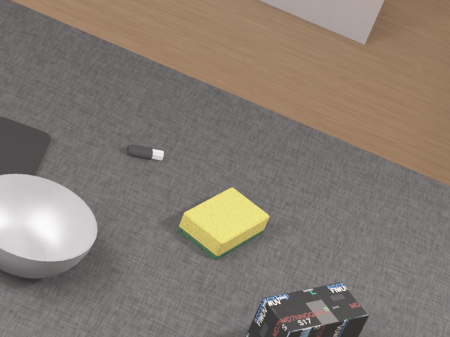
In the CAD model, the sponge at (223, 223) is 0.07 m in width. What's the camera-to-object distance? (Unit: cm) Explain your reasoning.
Physical span ≈ 7.0 cm (your figure)
Opposite edges: (209, 199), (237, 247)
Apparent span = sqrt((237 - 209)^2 + (247 - 199)^2) = 56 px
Focal length ≈ 1620 px
Distance = focal length * physical span / apparent span = 1620 * 7.0 / 56 = 202.5 cm
